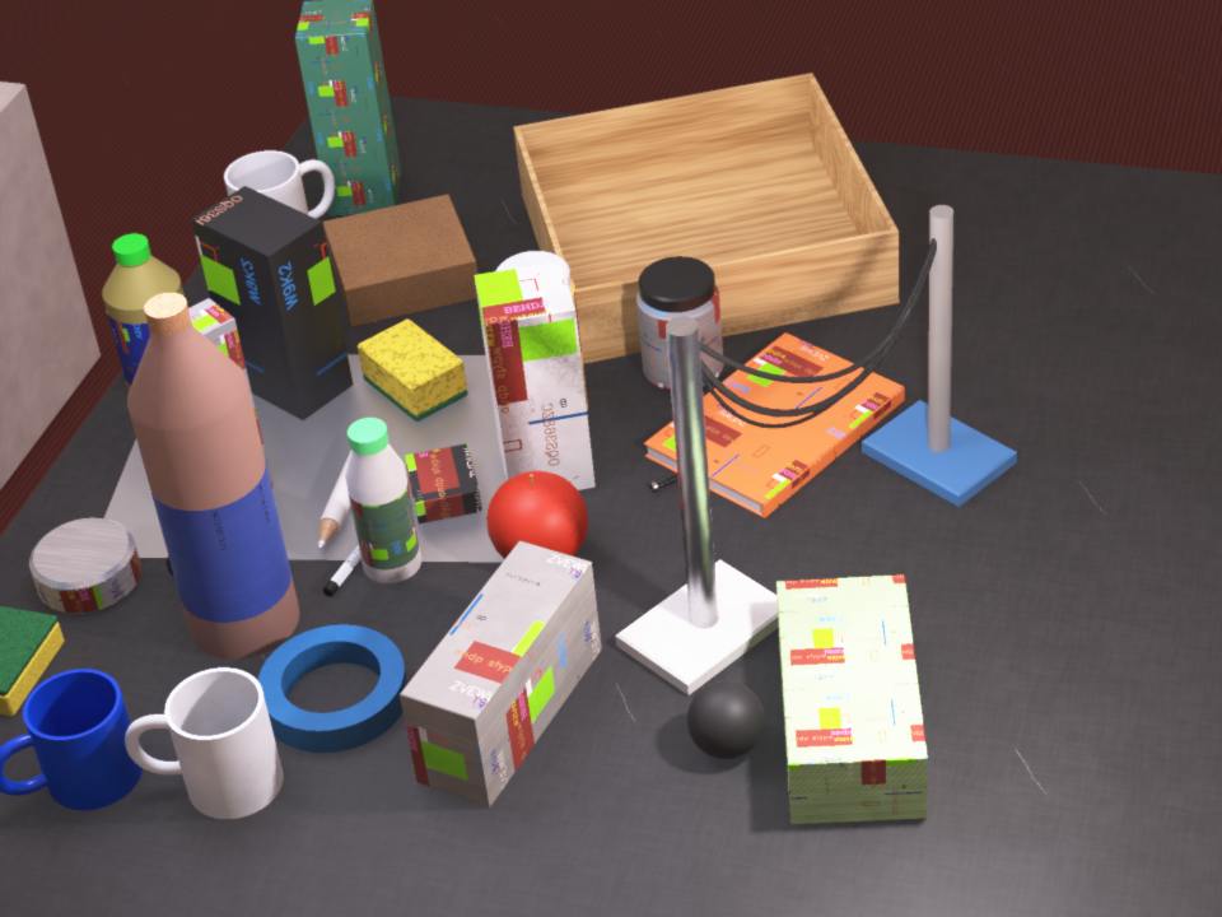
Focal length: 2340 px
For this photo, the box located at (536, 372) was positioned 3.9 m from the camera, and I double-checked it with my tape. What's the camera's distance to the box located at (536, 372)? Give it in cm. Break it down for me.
Depth = 390.0 cm (from the question)
No estimate is needed, so the answer is 390.0 cm.
